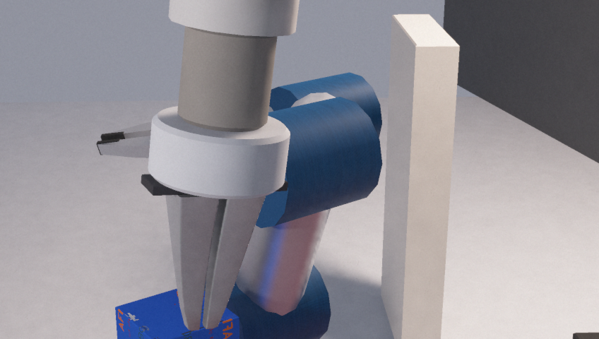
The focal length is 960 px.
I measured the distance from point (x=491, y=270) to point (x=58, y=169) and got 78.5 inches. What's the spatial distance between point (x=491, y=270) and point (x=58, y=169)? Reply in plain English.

Straight line: 78.5 inches.

